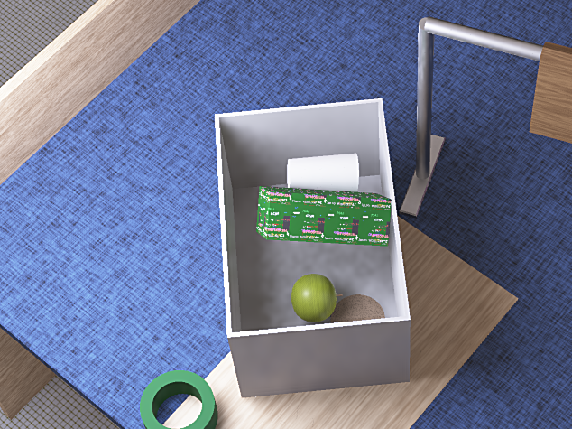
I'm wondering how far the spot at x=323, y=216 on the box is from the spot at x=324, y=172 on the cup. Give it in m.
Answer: 0.11
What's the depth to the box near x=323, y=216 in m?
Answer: 2.17
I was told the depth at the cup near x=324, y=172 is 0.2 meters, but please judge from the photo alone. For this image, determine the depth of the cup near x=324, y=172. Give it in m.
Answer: 2.26
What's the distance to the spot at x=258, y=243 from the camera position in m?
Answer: 2.41
